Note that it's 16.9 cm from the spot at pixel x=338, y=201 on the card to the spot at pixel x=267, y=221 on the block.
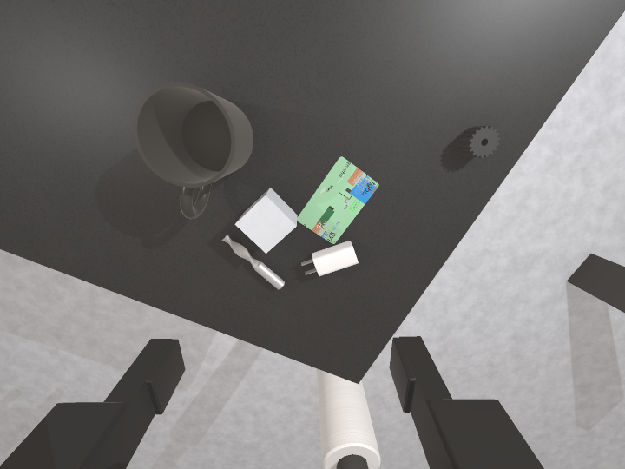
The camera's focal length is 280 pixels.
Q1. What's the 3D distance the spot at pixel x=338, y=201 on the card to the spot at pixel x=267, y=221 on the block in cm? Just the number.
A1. 16.9

